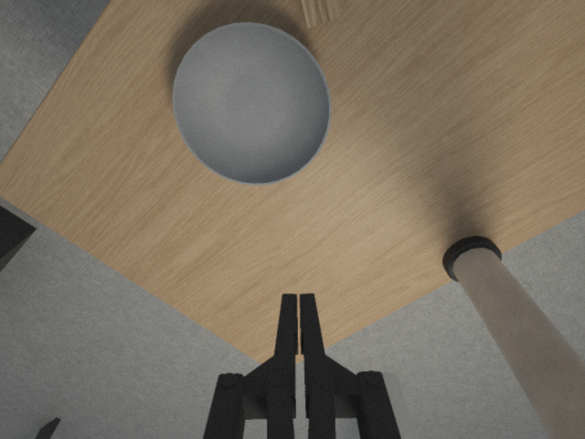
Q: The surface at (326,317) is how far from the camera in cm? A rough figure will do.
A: 64
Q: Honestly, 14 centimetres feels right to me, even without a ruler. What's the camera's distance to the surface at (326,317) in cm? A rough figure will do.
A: 64
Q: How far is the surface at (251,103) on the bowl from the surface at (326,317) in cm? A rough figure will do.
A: 43
